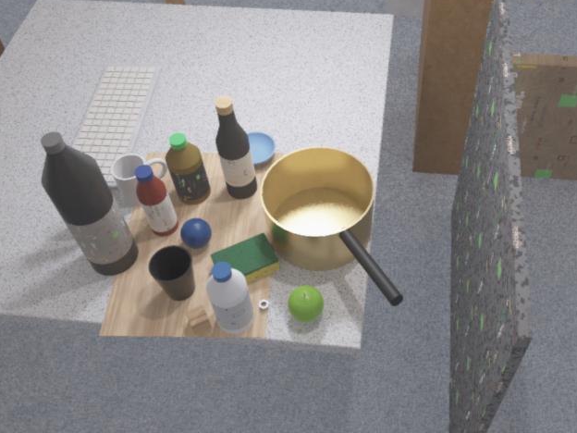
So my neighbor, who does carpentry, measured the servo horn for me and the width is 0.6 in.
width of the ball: 2.1 in
